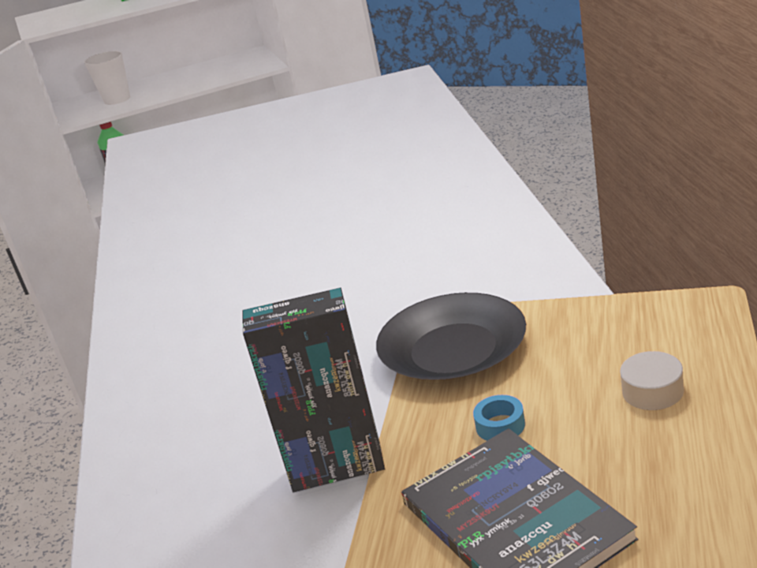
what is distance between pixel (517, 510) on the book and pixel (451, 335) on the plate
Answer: About 0.299 metres
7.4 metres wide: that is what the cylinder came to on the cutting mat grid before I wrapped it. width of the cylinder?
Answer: About 0.057 metres, going by the photo. Is 7.4 metres a typo?
